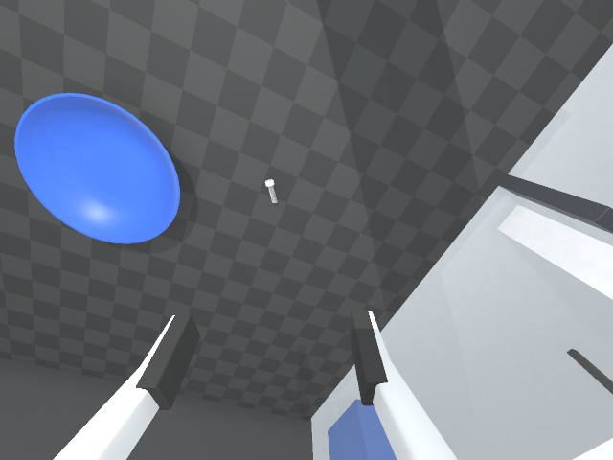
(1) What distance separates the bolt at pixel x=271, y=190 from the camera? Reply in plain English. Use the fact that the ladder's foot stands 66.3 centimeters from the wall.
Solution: Depth: 35.6 centimeters.
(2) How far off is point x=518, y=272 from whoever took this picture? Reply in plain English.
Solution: The camera is 155.6 centimeters from point x=518, y=272.
